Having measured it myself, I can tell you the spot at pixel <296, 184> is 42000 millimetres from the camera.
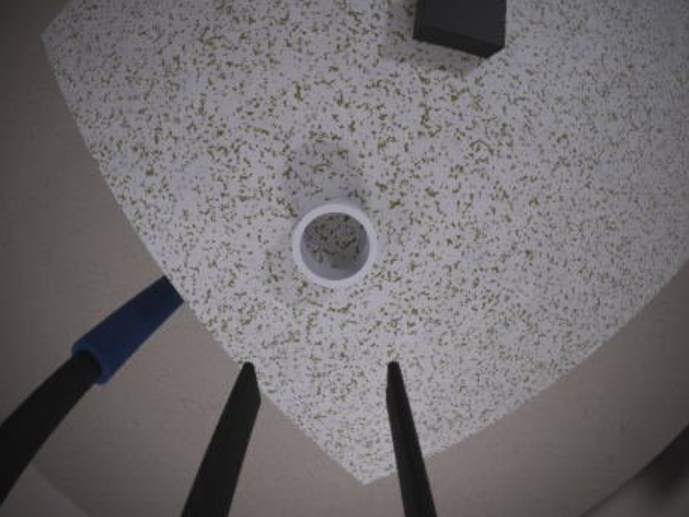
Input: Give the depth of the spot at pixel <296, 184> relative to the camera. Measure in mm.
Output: That 42000 millimetres doesn't fit this picture. I'd estimate 380 millimetres.
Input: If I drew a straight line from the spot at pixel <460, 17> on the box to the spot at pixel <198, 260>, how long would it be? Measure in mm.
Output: My estimate is 436 millimetres.
